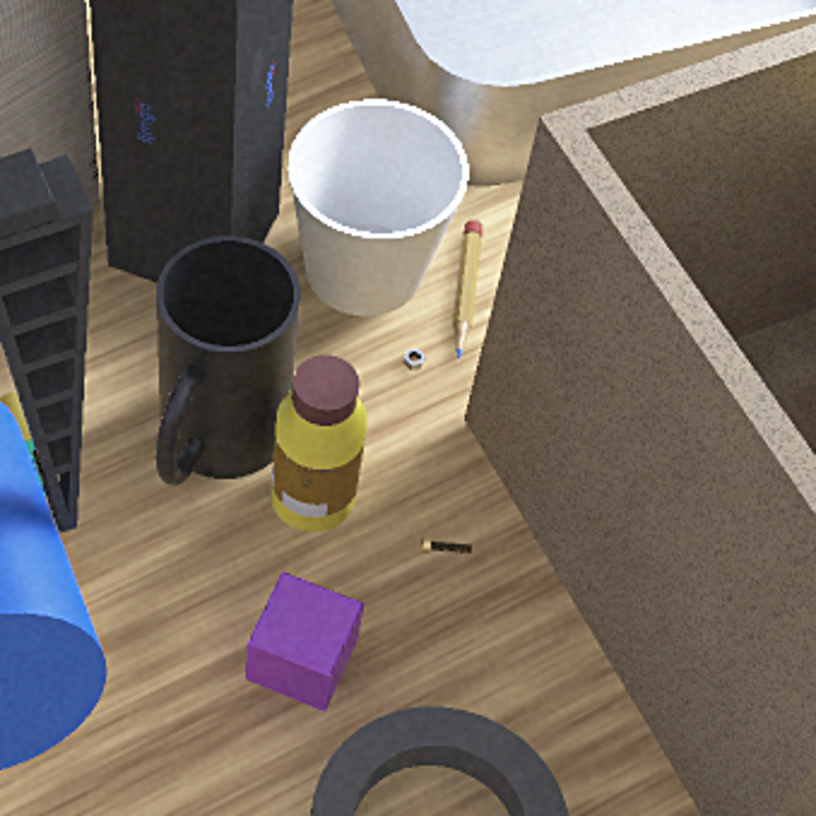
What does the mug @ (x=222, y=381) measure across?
6.3 centimeters

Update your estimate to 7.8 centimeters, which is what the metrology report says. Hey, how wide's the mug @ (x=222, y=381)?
7.8 centimeters

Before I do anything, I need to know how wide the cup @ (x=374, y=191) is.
10.9 centimeters

